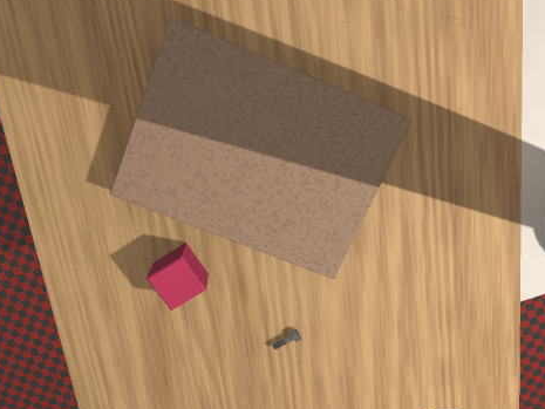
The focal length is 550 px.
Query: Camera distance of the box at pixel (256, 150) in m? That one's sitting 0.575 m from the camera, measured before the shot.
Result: 0.575 m
